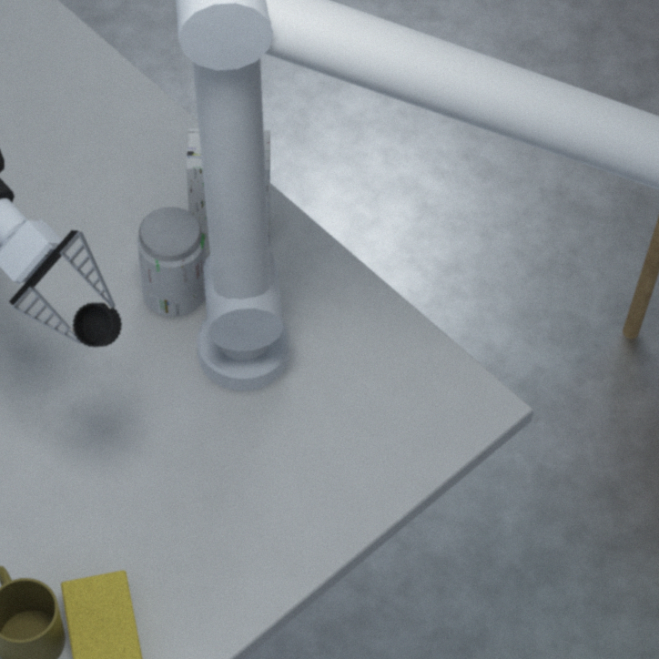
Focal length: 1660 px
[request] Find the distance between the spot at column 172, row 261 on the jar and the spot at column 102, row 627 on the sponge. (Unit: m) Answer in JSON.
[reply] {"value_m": 0.4}
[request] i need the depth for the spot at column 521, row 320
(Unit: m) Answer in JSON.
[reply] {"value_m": 2.9}
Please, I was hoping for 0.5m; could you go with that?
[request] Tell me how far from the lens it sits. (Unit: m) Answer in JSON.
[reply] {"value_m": 2.9}
